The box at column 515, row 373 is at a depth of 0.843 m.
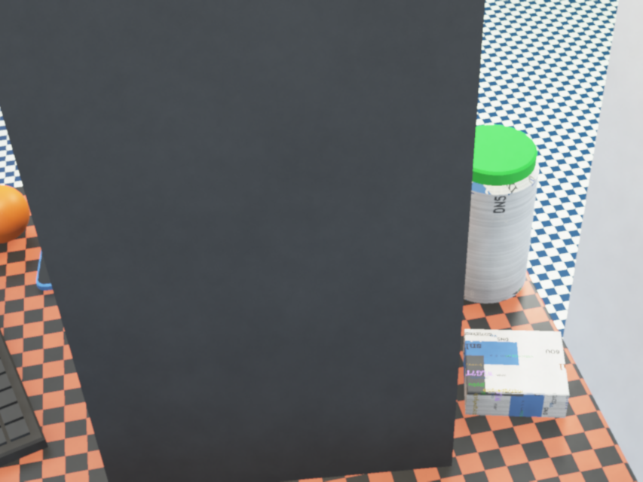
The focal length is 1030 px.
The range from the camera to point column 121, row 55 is 0.552 m.
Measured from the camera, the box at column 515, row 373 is 0.843 m away.
